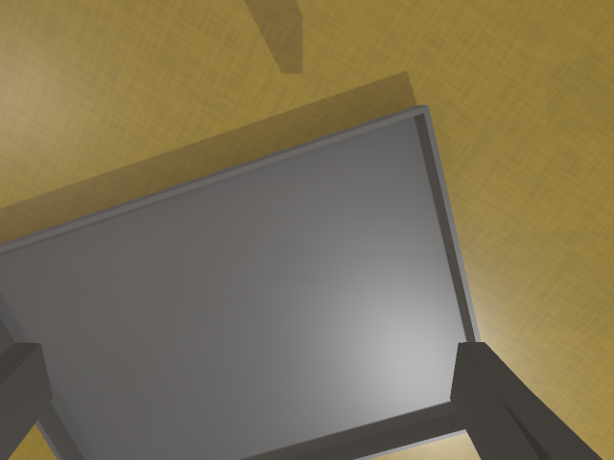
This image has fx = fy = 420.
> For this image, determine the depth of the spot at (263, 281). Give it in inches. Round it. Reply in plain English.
Roughly 8 inches from the viewpoint.
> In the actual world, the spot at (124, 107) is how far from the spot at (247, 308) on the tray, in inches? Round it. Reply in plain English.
roughly 4 inches
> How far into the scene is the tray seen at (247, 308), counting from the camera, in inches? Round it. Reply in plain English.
That's 8 inches.
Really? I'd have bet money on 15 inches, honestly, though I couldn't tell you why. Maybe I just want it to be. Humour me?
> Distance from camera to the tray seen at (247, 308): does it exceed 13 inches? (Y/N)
N
